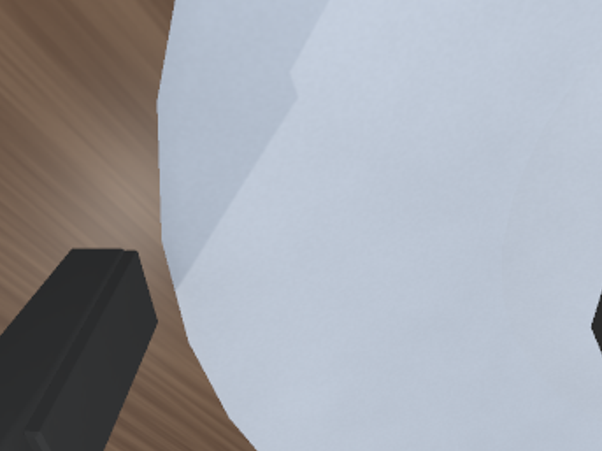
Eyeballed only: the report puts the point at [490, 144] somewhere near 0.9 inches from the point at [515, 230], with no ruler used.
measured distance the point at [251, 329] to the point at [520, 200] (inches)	2
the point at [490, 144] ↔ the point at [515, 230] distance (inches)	0.8
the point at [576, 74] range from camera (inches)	3.2
